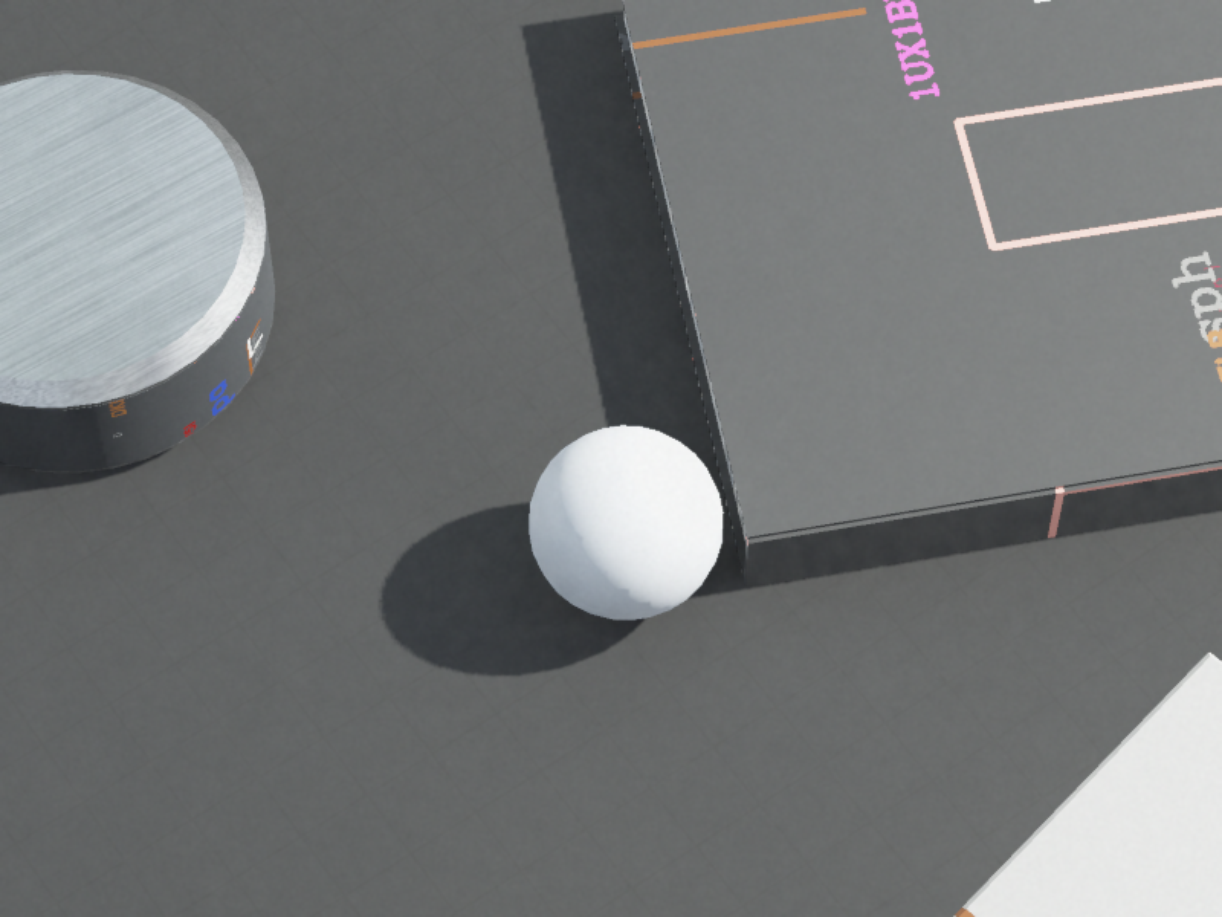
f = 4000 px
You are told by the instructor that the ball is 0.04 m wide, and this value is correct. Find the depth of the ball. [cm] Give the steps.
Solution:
Real size = 4.0 cm (from the question)
Endpoints: (529, 523), (721, 523)
Apparent size = 721 - 529 = 192 px
Depth = focal length * real size / apparent size = 4000 * 4.0 / 192 = 83.3 cm
